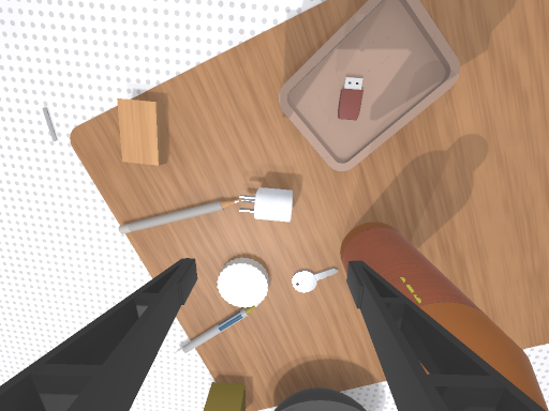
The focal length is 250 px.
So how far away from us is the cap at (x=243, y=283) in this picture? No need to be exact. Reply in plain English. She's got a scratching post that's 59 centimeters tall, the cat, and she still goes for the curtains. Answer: Somewhere near 27 centimeters.
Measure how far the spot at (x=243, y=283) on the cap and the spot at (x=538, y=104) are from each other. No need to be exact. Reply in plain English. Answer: That's roughly 31 centimeters.
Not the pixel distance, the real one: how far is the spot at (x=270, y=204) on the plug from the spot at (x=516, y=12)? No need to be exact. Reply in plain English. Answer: Close to 24 centimeters.
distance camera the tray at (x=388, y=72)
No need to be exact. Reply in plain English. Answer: That's 21 centimeters.
